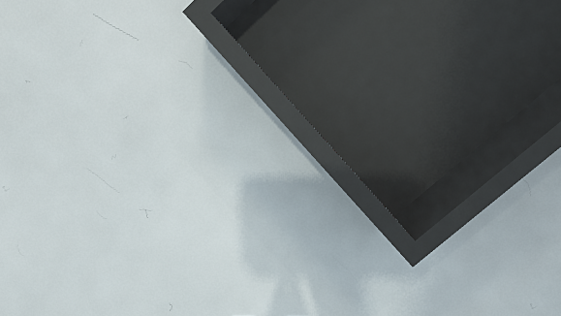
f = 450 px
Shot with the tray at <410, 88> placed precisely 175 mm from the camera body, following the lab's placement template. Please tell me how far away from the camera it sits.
It's 175 mm away.

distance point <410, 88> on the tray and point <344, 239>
Straight line: 65 mm.

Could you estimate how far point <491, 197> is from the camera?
It's 148 mm away.

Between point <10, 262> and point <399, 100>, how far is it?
It comes to 176 mm.

